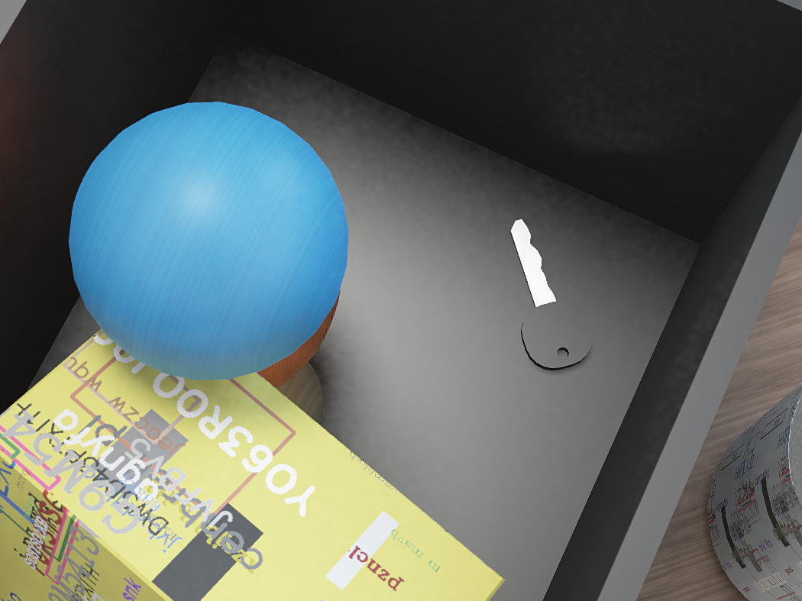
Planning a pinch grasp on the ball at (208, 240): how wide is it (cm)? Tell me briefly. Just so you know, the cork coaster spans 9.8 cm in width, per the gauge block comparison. Close to 6.6 cm.
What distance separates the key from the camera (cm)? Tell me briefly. Somewhere near 53.9 cm.
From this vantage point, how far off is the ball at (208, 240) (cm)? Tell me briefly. 35.7 cm from the camera.
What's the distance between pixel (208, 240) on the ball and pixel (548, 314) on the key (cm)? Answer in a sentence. They're about 20.7 cm apart.
